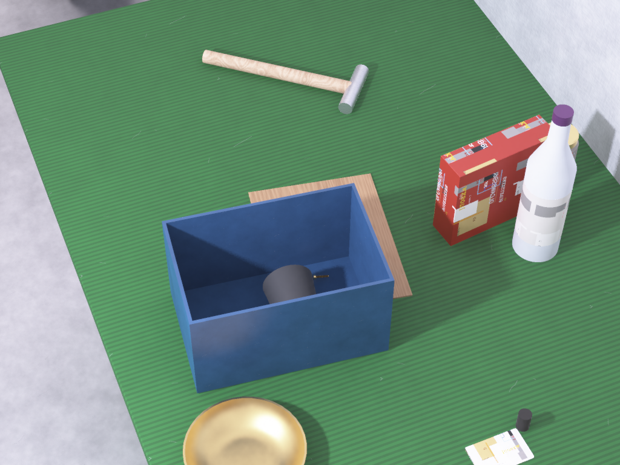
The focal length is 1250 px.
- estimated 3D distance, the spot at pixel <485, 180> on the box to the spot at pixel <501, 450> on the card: 0.43 m.
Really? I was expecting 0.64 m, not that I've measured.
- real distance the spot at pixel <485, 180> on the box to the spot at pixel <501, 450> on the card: 0.43 m.
